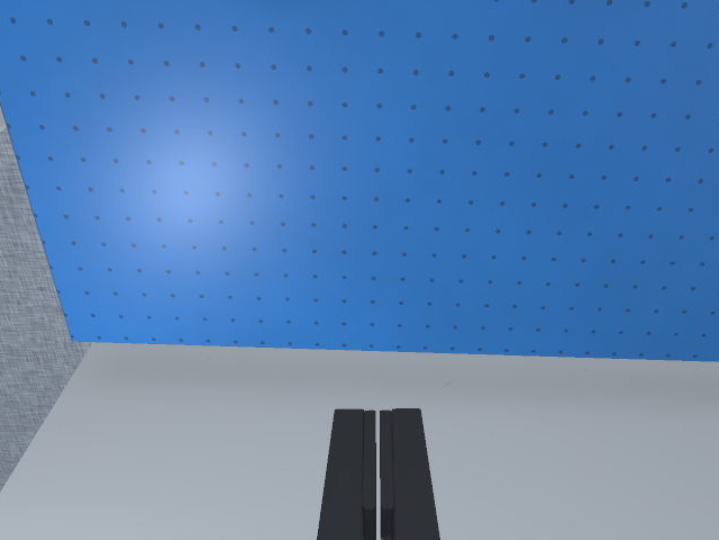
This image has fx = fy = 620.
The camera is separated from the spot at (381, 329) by 36.9cm.
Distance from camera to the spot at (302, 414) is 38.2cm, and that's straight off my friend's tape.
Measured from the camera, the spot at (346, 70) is 28.8cm away.
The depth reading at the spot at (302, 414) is 38.2cm.
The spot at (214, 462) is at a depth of 35.1cm.
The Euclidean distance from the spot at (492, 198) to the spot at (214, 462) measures 21.1cm.
